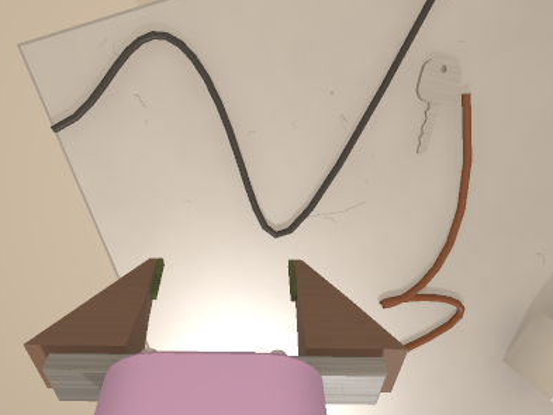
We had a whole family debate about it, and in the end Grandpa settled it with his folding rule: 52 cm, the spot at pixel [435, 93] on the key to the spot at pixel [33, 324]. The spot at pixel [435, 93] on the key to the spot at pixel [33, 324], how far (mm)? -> 520 mm.
